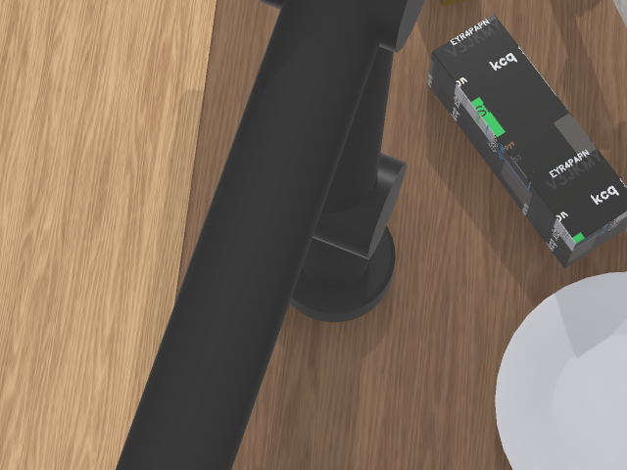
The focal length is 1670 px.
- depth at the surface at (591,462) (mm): 1389
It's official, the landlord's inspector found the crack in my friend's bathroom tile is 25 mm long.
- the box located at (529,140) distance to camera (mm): 1412
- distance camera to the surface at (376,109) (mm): 1100
